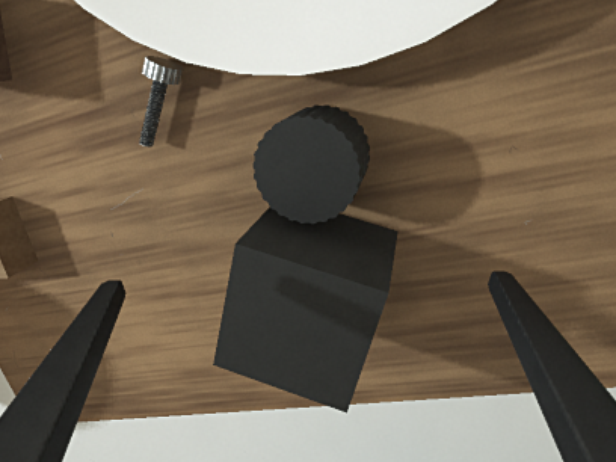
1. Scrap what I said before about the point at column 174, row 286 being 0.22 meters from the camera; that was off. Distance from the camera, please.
About 0.23 meters
